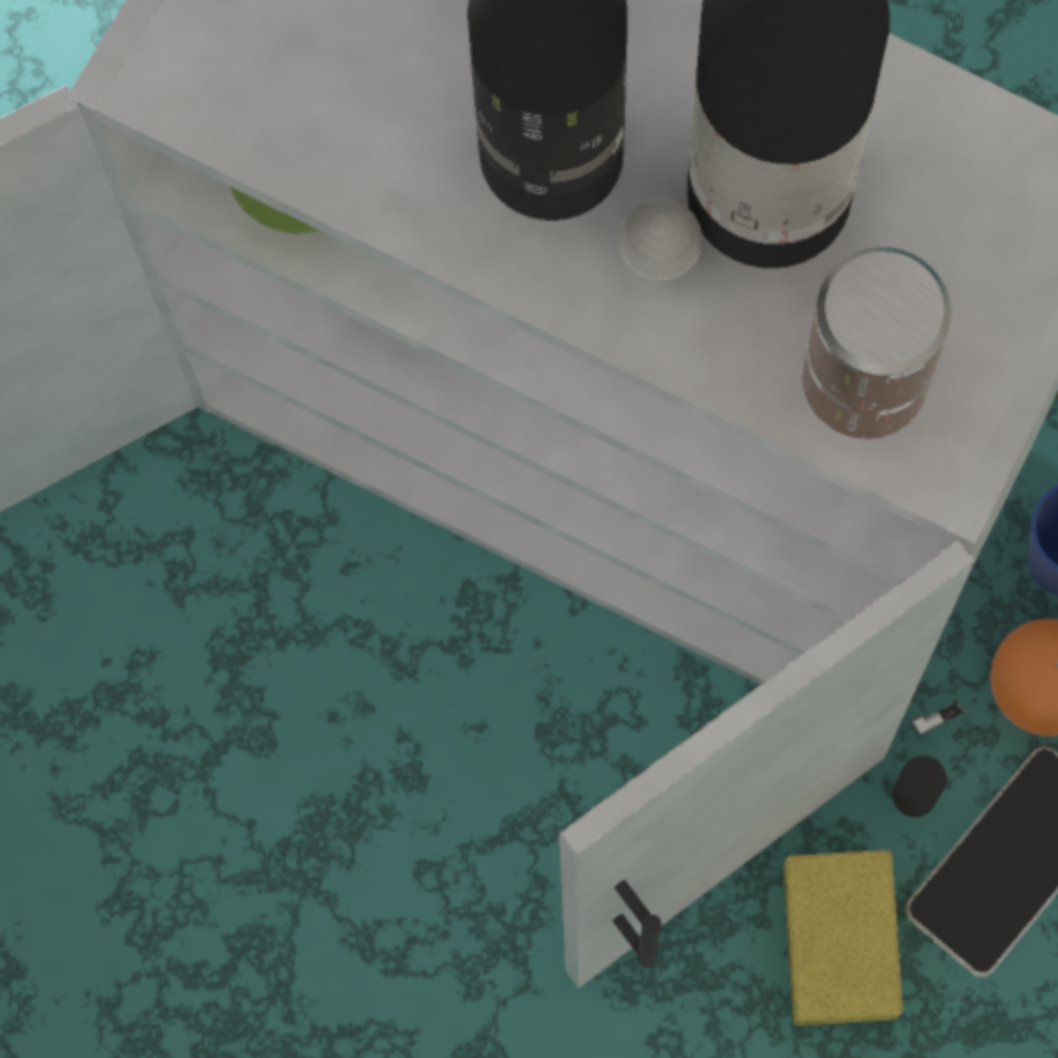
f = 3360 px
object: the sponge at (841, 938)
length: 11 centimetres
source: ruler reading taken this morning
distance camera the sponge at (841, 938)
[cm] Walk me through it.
Actual size = 11.0 cm (from the question)
Edge pixels: (837, 853), (847, 1023)
Apparent size = √((847 - 837)² + (1023 - 853)²) = 170 px
Distance from the camera = focal length · actual size / apparent size = 3360 · 11.0 / 170 = 217.4 cm
